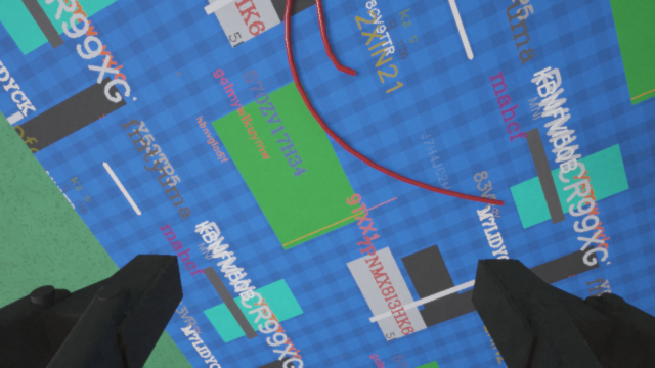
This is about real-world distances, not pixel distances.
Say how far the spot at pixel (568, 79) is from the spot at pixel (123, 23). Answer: Close to 40.3 cm.
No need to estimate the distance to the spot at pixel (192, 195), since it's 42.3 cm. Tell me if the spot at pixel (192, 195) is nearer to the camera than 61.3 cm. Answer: Yes.
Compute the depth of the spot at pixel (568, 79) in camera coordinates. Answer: 37.1 cm.
